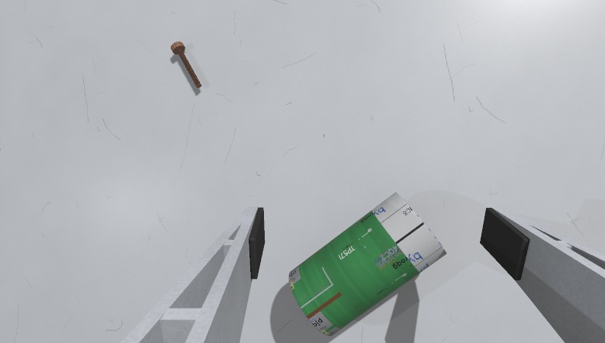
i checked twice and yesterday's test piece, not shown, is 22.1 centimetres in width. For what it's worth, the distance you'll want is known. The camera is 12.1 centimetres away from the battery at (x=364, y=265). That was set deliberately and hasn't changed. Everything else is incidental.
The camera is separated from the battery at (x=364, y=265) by 12.1 centimetres.
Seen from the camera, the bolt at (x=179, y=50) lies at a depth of 16.6 centimetres.
